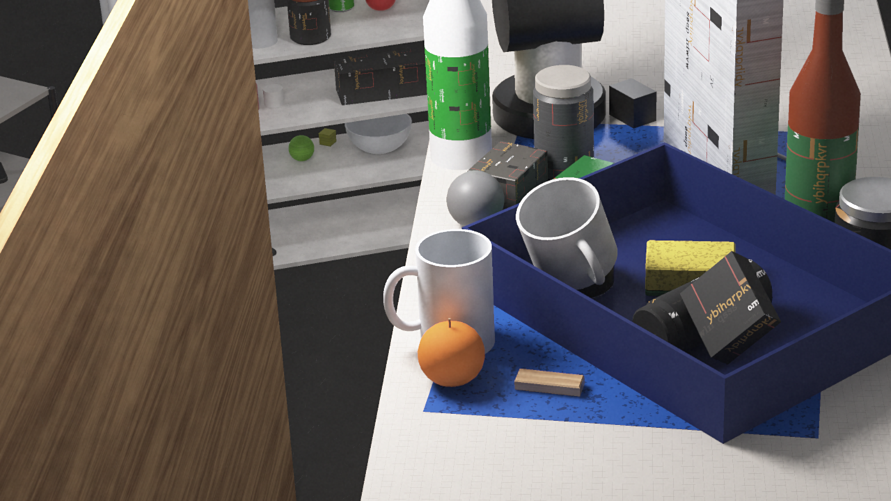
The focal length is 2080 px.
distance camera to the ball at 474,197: 2.35m
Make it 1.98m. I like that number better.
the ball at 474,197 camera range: 2.35m
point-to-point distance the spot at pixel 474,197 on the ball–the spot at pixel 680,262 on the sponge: 0.26m
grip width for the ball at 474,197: 0.06m
